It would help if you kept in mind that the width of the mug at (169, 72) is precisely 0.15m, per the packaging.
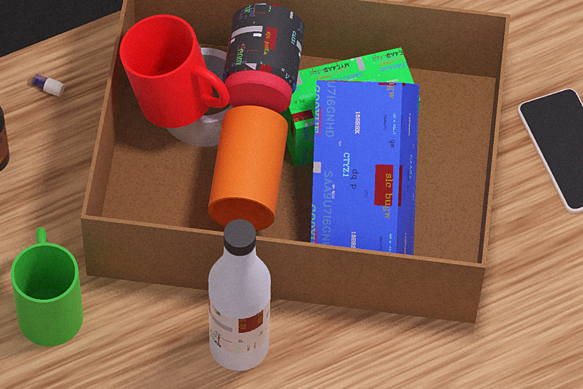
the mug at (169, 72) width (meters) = 0.15
